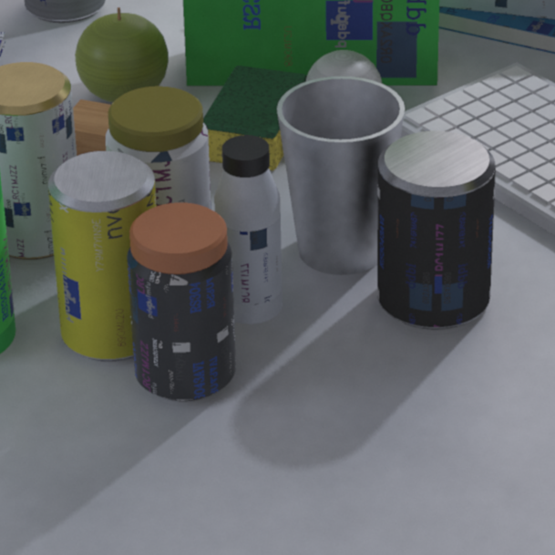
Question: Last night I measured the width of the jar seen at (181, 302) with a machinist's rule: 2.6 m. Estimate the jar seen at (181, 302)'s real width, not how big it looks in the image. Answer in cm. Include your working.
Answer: 2.6 m can't be right, so I'll go by the picture.
Distance from the camera ≈ 137.4 cm
Endpoints: (130, 303), (232, 299)
Size in pixels = √((232 − 130)² + (303 − 299)²) = 102 px
Focal length ≈ 2260 px
Physical size = distance from the camera × size in pixels / focal length = 137.4 × 102 / 2260 = 6.2 cm
